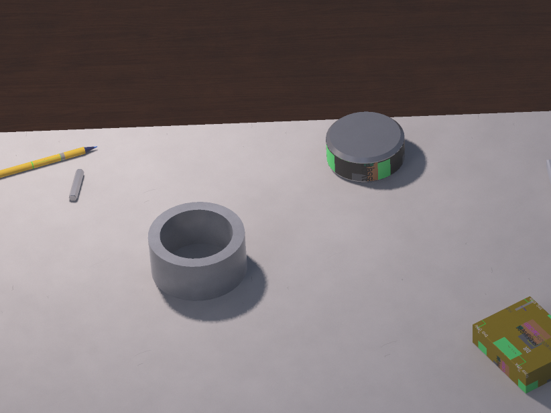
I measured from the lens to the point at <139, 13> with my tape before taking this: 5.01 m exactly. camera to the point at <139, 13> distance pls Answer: That's given as 5.01 m.
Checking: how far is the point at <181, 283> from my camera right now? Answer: 3.28 m.
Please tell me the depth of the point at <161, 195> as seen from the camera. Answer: 3.43 m.
